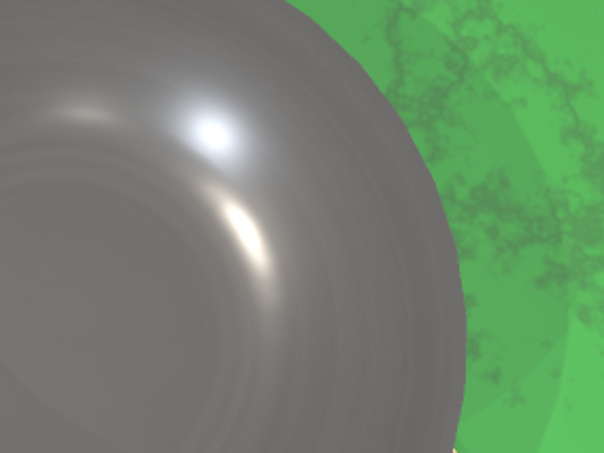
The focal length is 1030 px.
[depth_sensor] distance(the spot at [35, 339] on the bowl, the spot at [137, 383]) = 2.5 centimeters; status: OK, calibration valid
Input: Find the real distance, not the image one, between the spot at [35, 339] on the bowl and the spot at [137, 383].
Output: 2.5 centimeters
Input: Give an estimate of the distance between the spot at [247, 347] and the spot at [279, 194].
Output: about 3.5 centimeters
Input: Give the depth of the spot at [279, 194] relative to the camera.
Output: about 23.2 centimeters
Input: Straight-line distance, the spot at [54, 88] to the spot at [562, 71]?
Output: about 12.7 centimeters
